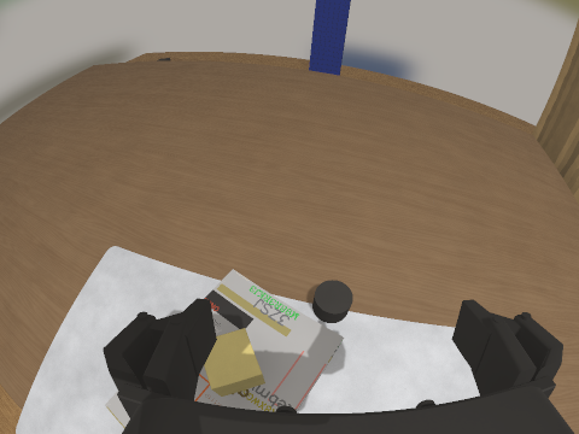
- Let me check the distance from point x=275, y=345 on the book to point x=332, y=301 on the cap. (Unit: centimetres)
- 7.2 cm
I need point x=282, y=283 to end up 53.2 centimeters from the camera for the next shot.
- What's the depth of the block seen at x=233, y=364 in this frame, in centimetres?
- 20.4 cm
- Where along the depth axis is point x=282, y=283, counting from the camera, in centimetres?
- 32.4 cm
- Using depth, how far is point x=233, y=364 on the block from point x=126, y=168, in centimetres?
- 42.7 cm
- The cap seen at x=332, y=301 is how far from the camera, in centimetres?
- 28.1 cm
